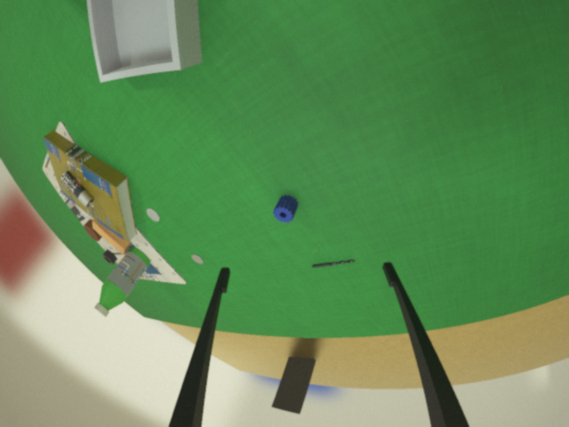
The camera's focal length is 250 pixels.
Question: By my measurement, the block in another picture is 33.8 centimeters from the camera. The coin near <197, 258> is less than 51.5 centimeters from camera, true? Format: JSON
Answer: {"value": true}

